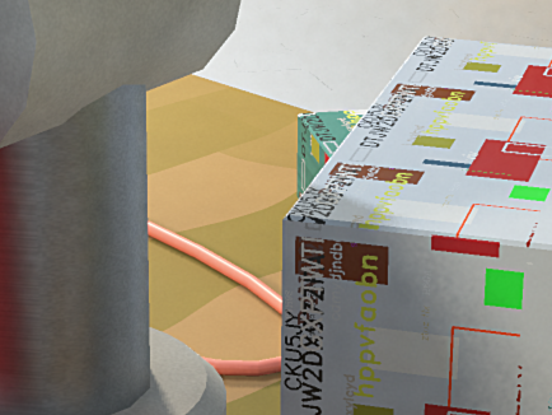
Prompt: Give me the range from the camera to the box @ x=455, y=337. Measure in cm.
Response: 38 cm

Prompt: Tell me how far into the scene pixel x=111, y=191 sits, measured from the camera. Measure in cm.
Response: 39 cm

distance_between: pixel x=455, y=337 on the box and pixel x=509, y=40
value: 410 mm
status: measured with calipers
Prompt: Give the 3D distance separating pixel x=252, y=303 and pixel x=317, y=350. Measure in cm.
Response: 15.3 cm

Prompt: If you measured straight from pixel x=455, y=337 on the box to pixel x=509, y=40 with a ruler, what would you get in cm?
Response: 41 cm

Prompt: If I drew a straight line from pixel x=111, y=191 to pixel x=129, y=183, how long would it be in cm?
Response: 0.5 cm

